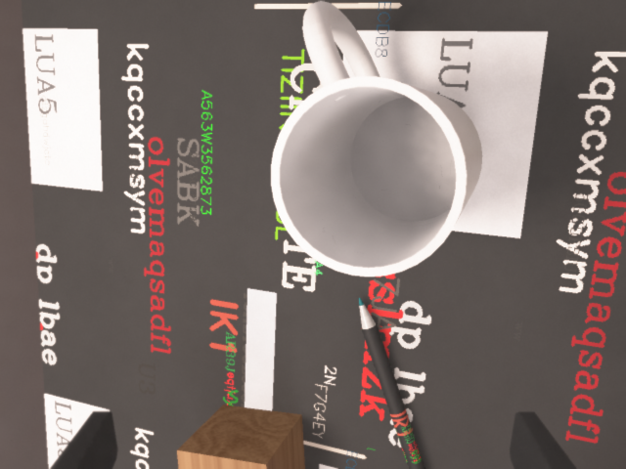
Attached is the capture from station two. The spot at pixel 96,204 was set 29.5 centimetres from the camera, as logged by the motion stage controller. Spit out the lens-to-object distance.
29.5 centimetres

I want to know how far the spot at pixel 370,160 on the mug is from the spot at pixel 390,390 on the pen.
About 10.2 centimetres

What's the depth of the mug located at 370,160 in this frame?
About 23.9 centimetres

